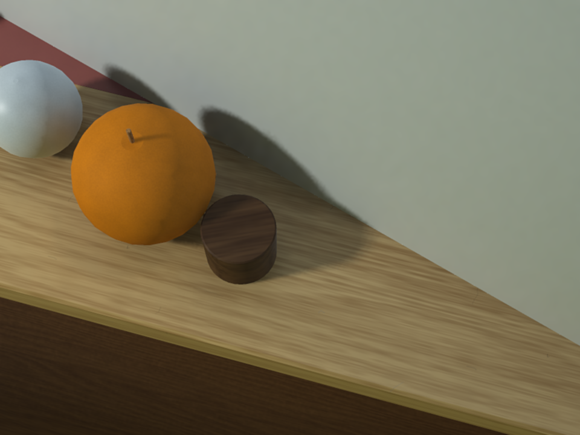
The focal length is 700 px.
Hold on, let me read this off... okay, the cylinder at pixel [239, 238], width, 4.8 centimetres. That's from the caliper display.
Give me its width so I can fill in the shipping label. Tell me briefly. 4.8 centimetres wide.
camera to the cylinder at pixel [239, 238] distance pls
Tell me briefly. The camera is 45.4 centimetres from the cylinder at pixel [239, 238].
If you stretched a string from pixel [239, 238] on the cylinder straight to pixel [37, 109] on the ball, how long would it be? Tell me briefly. It comes to 16.2 centimetres.
